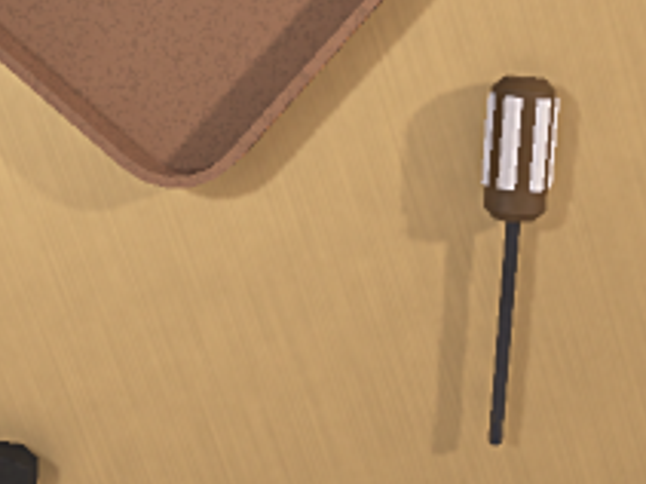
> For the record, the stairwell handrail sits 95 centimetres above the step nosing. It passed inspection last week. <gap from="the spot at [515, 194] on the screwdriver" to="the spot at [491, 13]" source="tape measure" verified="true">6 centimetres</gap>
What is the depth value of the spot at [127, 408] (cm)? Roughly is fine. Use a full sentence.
The camera is separated from the spot at [127, 408] by 42 centimetres.
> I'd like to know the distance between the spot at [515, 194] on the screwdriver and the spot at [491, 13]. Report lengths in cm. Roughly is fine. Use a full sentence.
The segment joining the spot at [515, 194] on the screwdriver and the spot at [491, 13] has a length of 6 centimetres.
